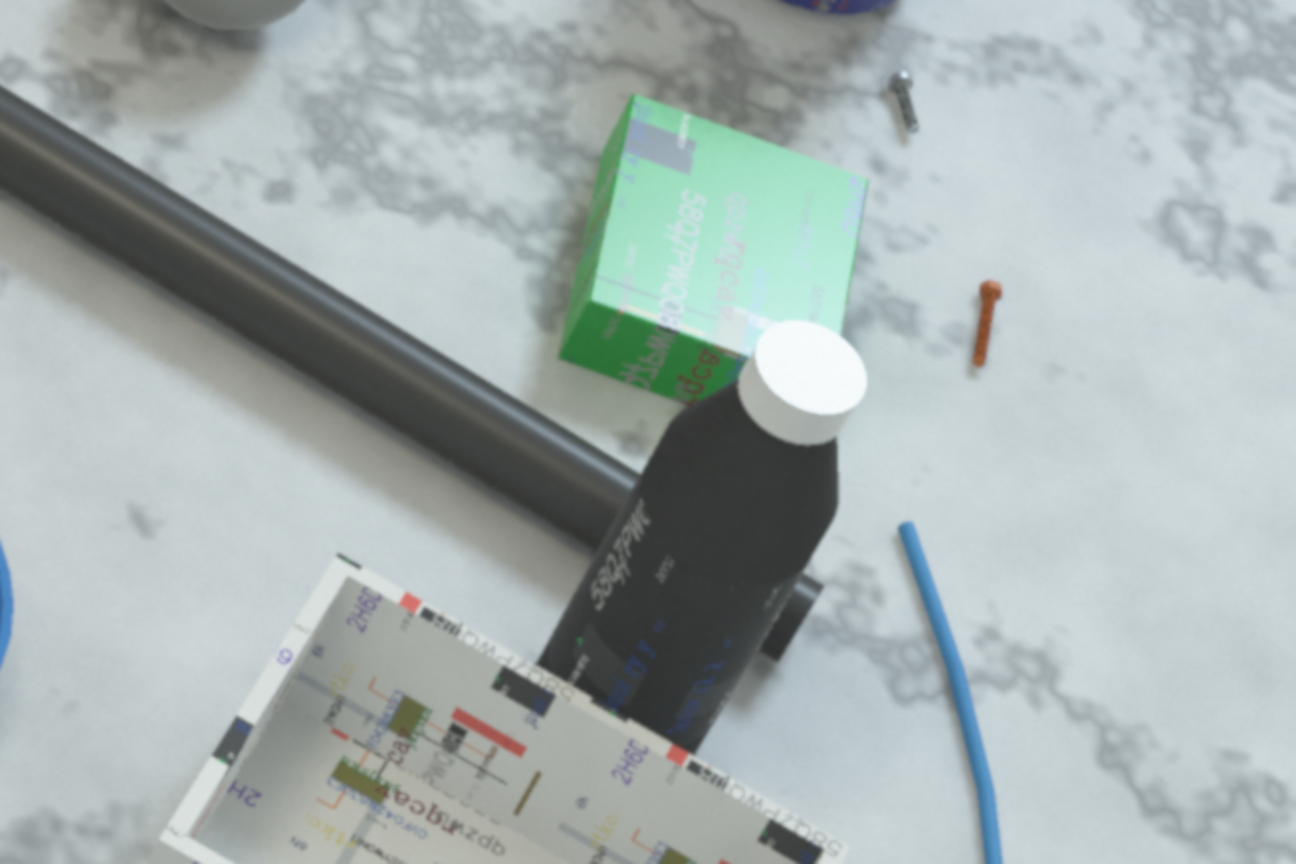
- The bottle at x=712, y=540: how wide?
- 0.05 m
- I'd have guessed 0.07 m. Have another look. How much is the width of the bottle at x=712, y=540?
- 0.05 m
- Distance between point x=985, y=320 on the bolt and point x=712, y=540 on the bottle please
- 0.24 m
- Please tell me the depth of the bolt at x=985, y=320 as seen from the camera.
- 2.09 m
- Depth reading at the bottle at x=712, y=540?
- 1.87 m
